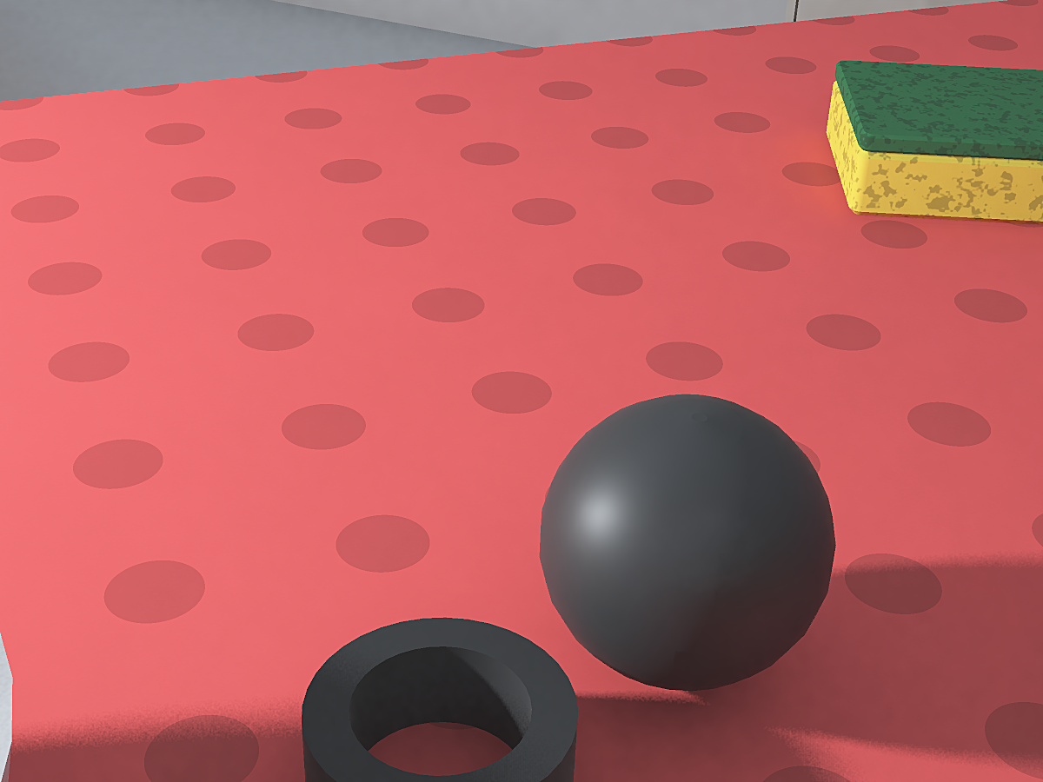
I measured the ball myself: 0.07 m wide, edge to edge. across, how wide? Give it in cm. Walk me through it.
True size = 7.0 cm (from the question)
Answer: 7.0 cm
